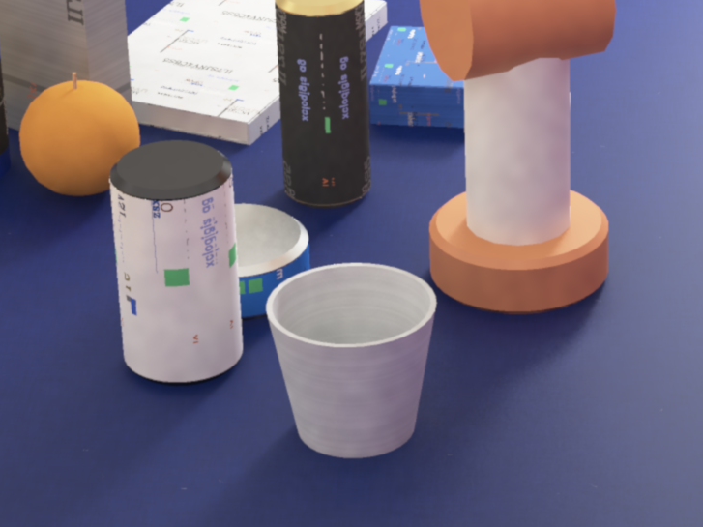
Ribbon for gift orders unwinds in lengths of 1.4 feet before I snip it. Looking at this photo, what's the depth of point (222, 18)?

7.1 feet.

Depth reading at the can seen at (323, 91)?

Roughly 6.3 feet from the viewpoint.

